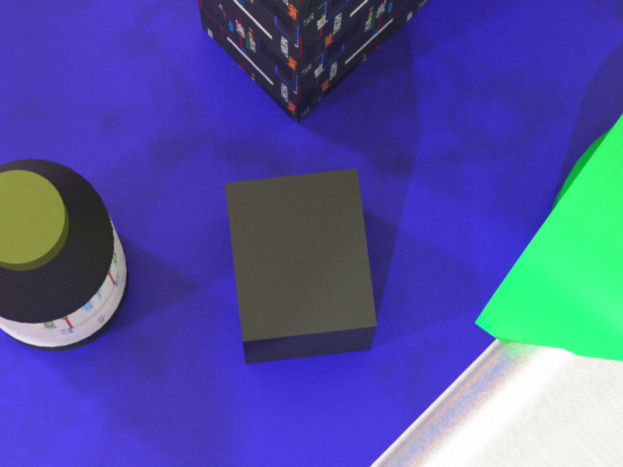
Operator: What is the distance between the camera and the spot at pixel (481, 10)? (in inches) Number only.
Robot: 32.5
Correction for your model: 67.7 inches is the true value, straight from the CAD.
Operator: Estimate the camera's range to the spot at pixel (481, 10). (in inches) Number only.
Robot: 67.7
